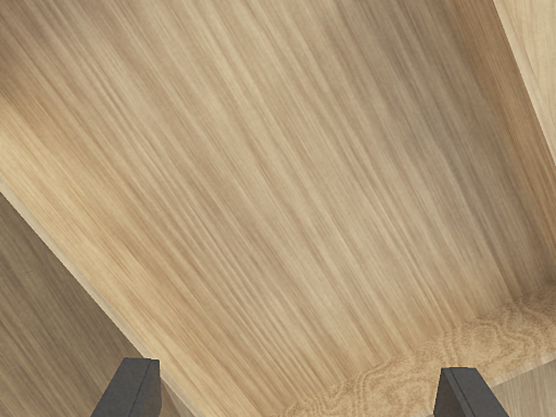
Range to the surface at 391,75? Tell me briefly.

Measured from the camera, the surface at 391,75 is 25.1 centimetres away.

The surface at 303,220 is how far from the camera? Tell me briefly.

The distance from the camera to the surface at 303,220 is 28 centimetres.

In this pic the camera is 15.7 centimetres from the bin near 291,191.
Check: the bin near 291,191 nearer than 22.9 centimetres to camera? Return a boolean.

True

